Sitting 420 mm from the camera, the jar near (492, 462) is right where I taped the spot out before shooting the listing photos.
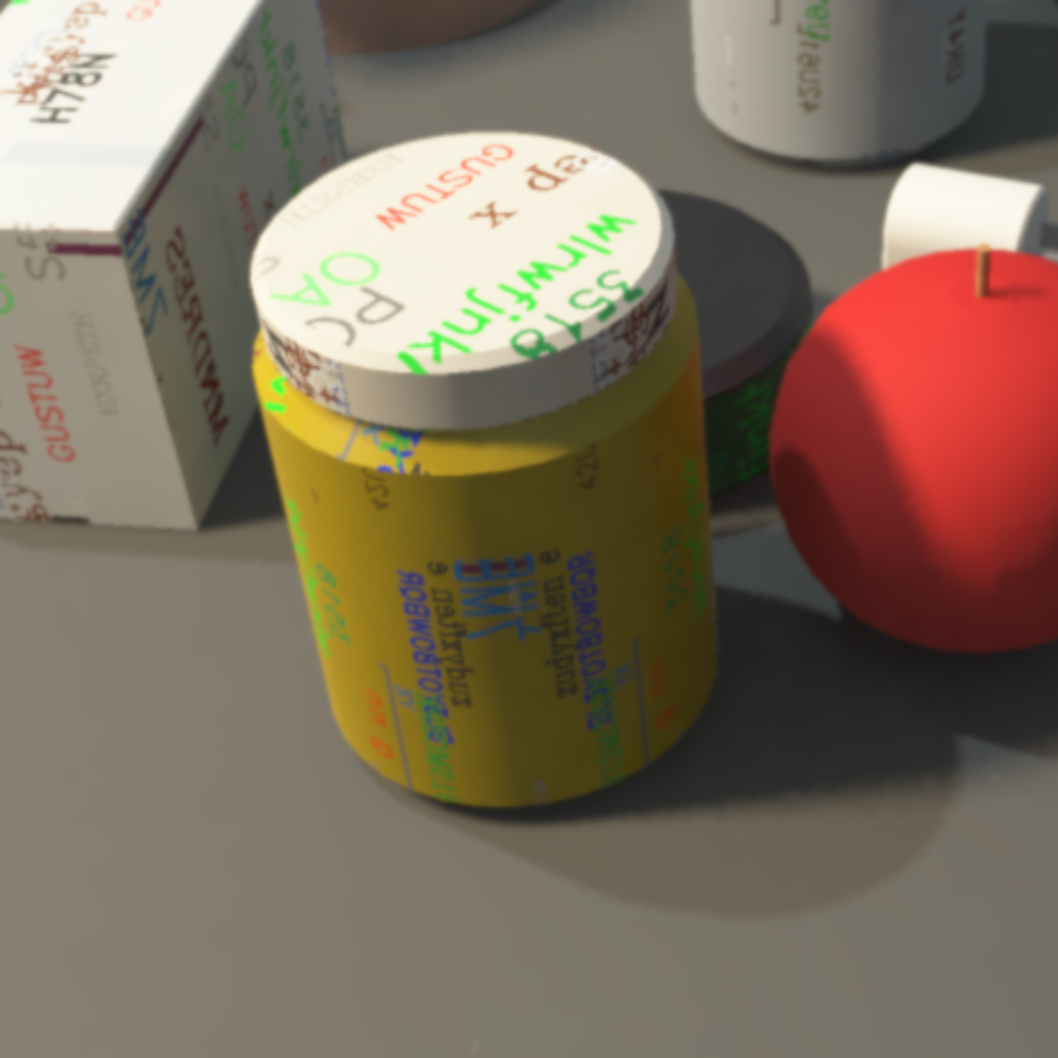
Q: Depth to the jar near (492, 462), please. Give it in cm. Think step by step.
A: Distance ≈ 42.0 cm (from the question)
Answer: 42.0 cm
